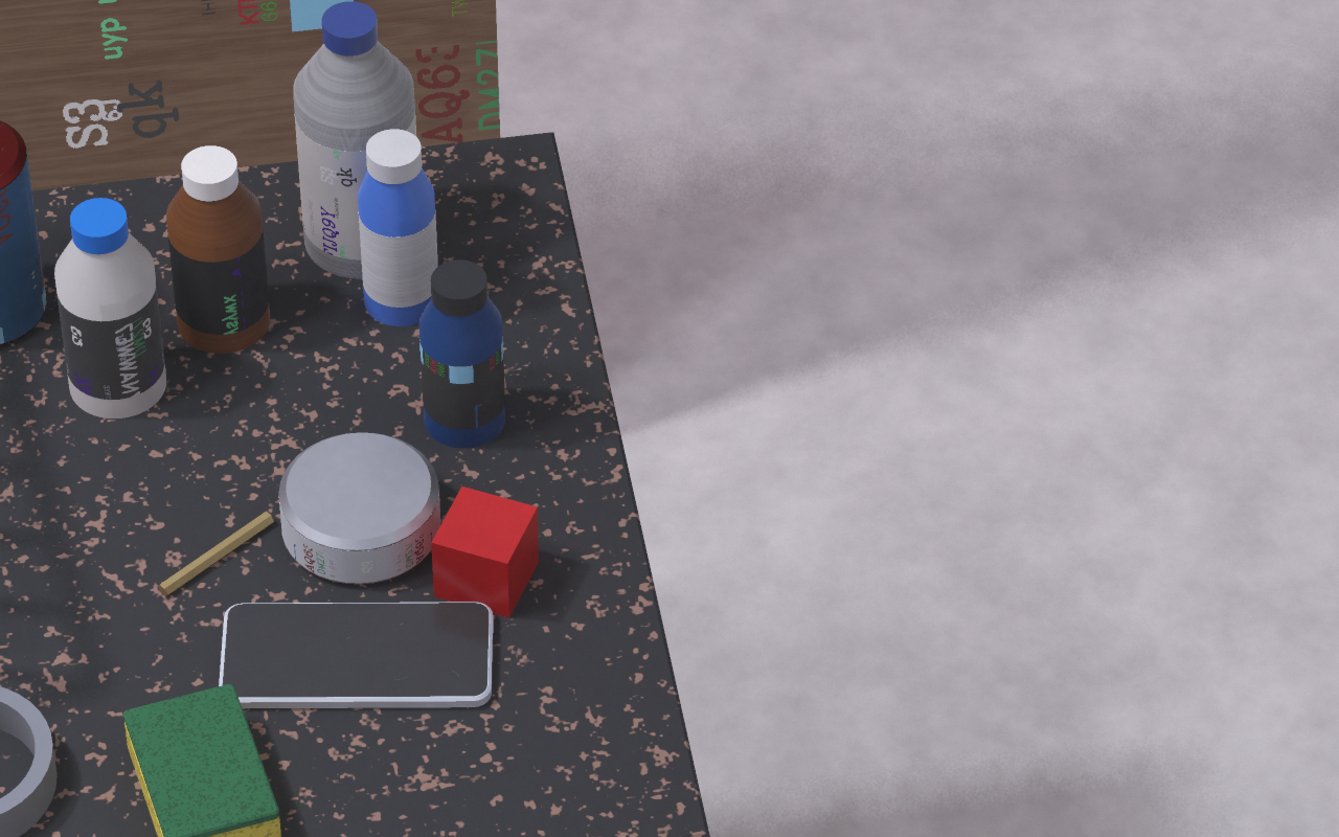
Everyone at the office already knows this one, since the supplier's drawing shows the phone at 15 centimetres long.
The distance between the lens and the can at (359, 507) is 265 centimetres.
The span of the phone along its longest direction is 15 centimetres.
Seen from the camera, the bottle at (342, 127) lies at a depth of 275 centimetres.
